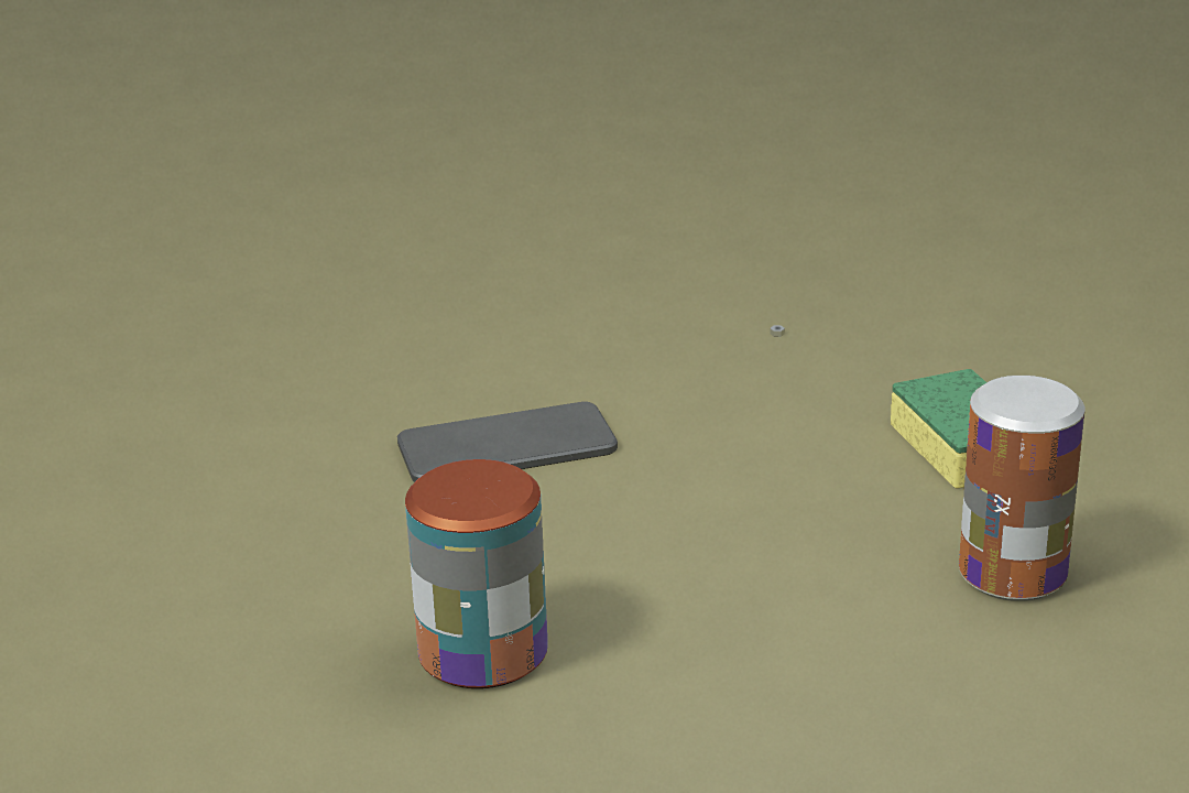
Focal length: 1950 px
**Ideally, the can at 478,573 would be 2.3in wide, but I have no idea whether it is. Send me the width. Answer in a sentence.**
Width-wise, the can at 478,573 comes in at 2.8in.

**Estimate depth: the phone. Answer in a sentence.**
Seen from the camera, the phone lies at a depth of 52.2in.

